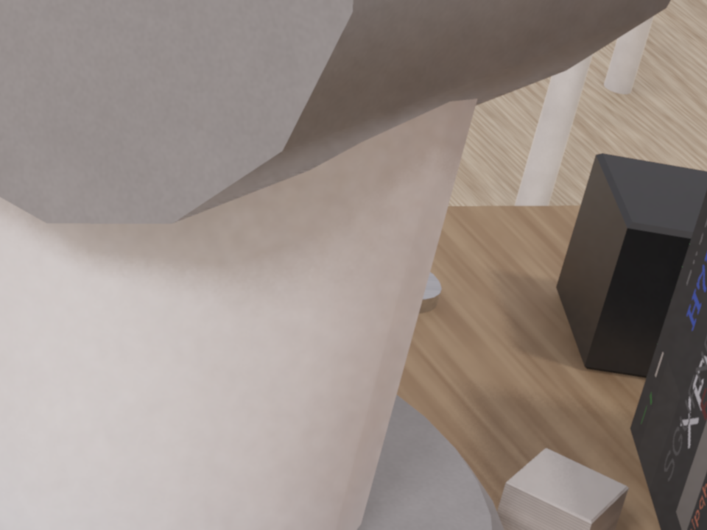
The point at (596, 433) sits 55.3cm from the camera.
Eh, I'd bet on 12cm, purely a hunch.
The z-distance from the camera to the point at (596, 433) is 55.3cm.
